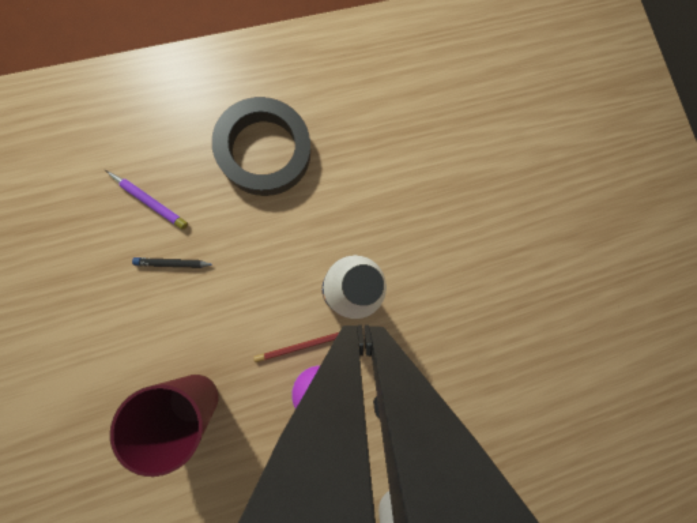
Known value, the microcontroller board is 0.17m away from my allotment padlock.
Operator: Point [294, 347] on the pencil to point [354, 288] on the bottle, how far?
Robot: ~0.174m
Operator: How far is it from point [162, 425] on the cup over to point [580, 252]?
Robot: It's about 0.53m.
